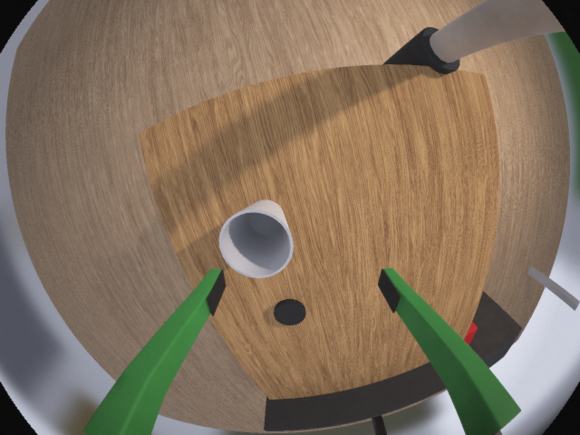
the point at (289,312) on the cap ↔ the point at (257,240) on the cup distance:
6 inches
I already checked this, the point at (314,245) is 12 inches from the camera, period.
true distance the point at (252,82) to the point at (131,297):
74.7 inches
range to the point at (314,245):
12 inches
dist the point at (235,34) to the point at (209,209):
45.5 inches
